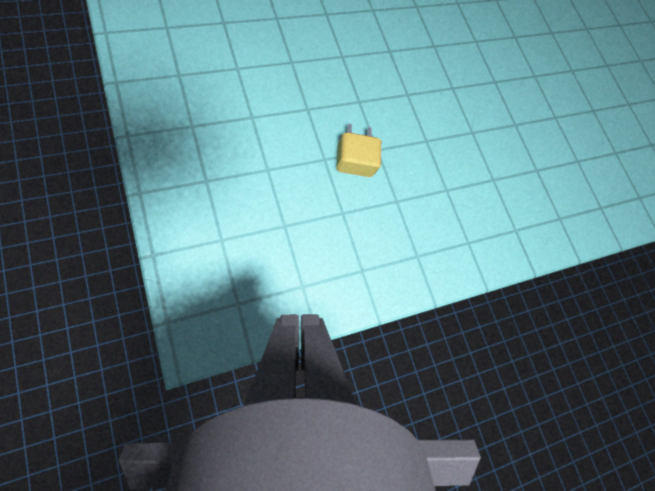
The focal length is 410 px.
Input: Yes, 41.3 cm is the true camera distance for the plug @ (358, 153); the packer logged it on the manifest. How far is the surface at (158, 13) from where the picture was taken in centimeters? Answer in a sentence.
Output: That's 43.9 cm.
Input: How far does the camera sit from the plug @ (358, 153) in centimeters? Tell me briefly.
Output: From what you told me, 41.3 cm.
